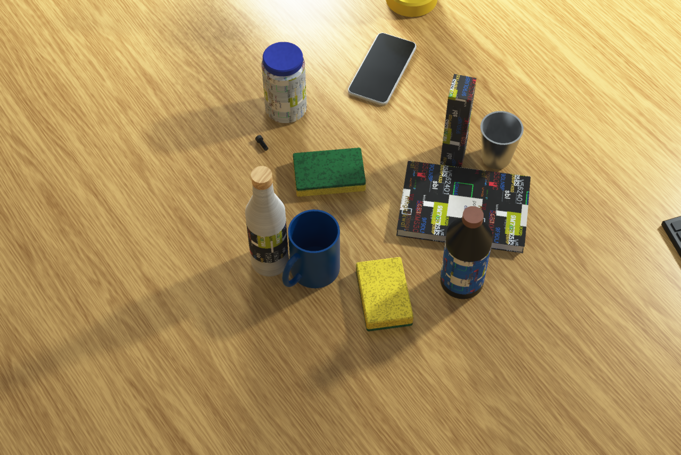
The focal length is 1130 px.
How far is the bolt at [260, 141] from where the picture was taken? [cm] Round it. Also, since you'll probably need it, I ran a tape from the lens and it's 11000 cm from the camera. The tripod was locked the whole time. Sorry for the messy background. It looks closer to 192 cm, so I'd double-check that 11000 cm.
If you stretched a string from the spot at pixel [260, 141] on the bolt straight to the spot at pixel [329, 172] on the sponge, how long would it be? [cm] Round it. 14 cm.
